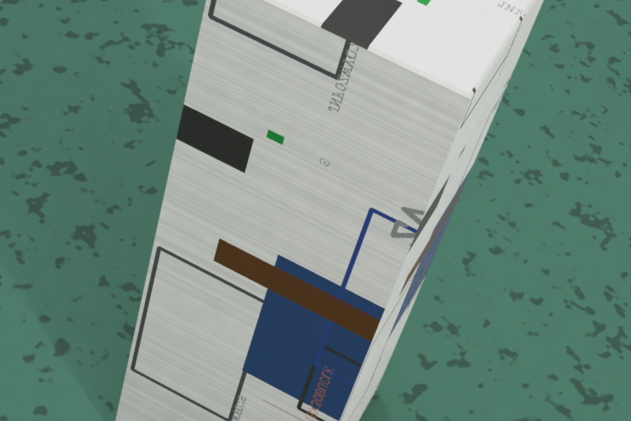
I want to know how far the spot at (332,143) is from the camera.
about 34.8 centimetres
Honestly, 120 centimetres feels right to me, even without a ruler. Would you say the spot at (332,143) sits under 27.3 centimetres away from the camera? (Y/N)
N
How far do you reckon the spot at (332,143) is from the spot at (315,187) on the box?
about 1.6 centimetres
